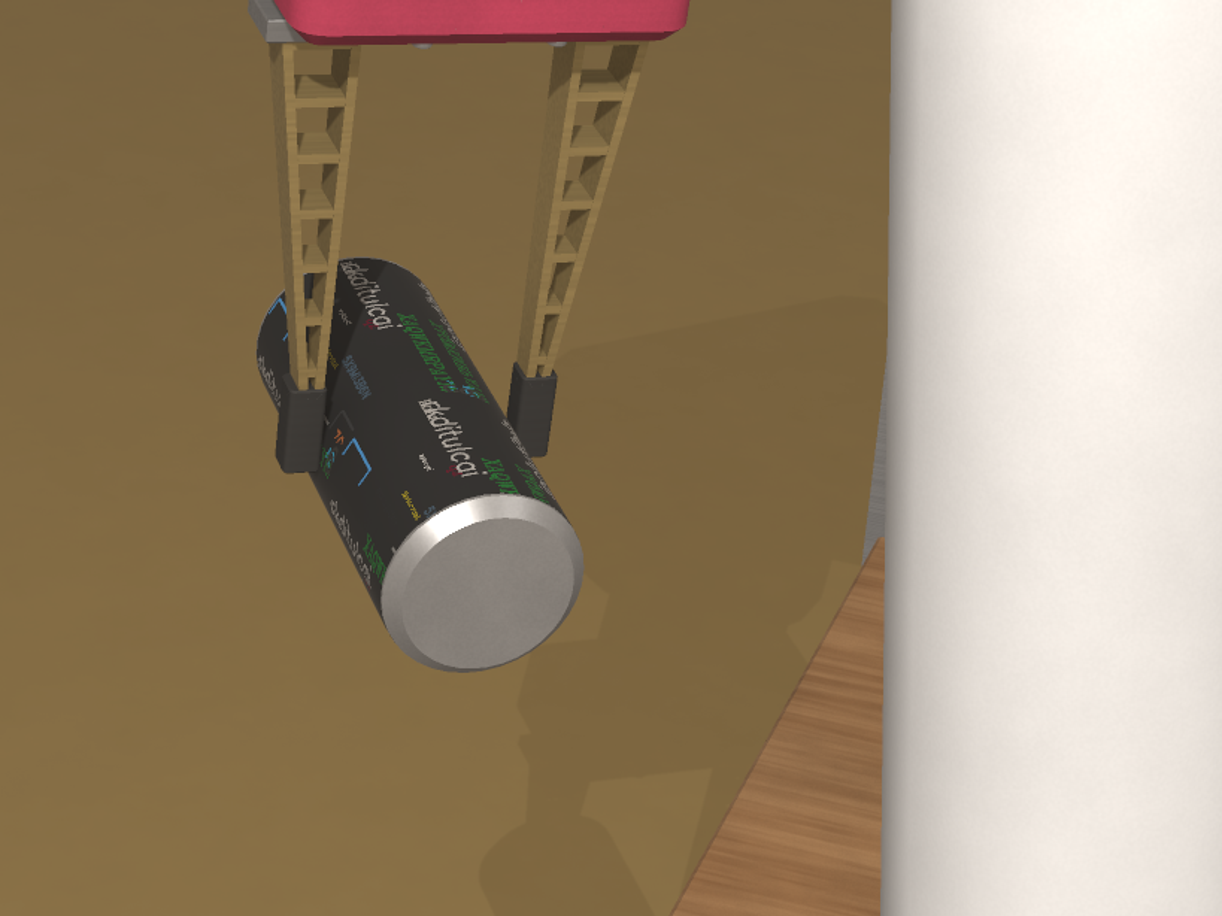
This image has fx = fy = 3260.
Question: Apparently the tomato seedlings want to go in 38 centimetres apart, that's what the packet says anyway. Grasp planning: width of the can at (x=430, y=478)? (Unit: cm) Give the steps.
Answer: Distance from the camera ≈ 84.0 cm
Edges: (331, 517), (503, 414)
Apparent size = √((503 - 331)² + (517 - 414)²) = 200 px
True size = distance from the camera × apparent size / focal length = 84.0 × 200 / 3260 = 5.2 cm
